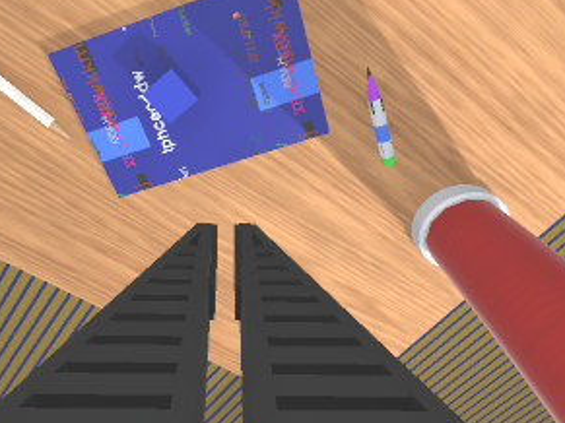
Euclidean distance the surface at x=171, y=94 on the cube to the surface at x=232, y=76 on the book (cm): 5.8
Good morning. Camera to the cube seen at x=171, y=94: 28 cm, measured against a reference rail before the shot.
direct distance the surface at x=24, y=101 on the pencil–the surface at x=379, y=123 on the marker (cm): 31
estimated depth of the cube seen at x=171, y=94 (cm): 28
